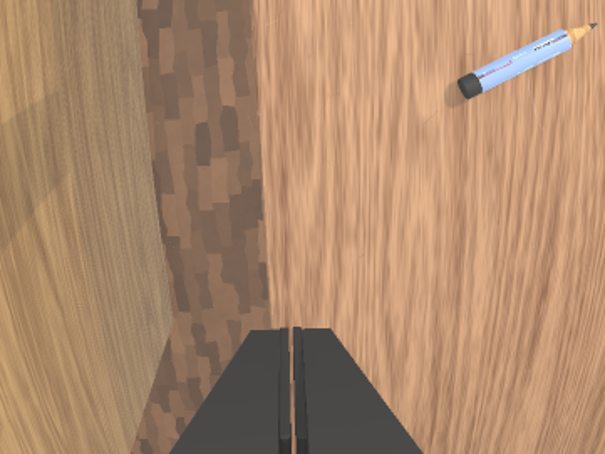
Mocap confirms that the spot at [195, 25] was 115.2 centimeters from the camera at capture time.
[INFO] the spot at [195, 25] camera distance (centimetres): 115.2
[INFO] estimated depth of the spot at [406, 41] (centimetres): 35.5
